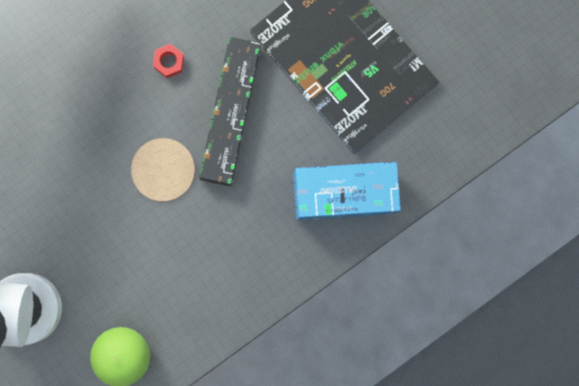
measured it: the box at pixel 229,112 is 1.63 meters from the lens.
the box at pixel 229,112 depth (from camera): 1.63 meters
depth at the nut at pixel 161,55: 1.66 meters
